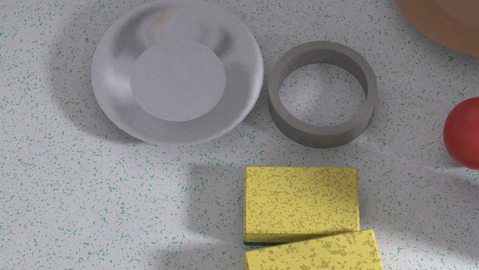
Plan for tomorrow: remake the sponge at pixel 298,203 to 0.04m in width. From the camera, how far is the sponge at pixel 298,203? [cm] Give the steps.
Real span ≈ 6.2 cm
Opposite edges: (301, 166), (301, 240)
Span in the image = 240 − 166 = 74 px
Focal length ≈ 1640 px
Distance from the camera = focal length × real span ÷ span in the image = 1640 × 6.2 ÷ 74 = 137.4 cm
